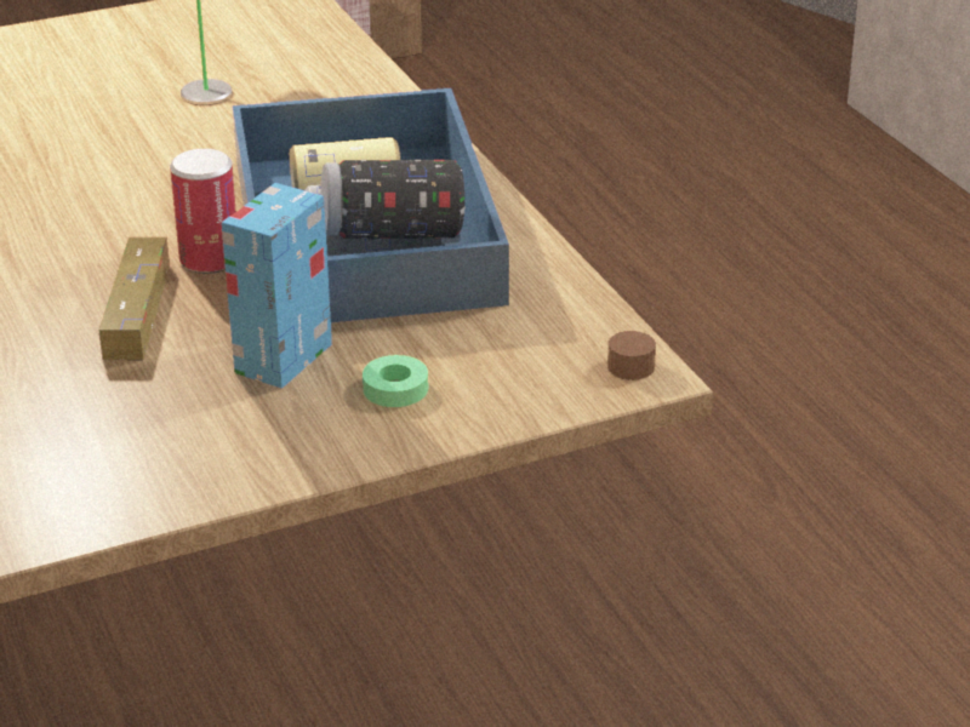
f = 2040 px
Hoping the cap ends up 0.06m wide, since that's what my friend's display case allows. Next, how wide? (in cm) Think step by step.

Depth ≈ 202.8 cm
Edges: (608, 355), (655, 355)
Size in the image = 655 − 608 = 47 px
Actual size = depth × size in the image ÷ focal length = 202.8 × 47 ÷ 2040 = 4.7 cm
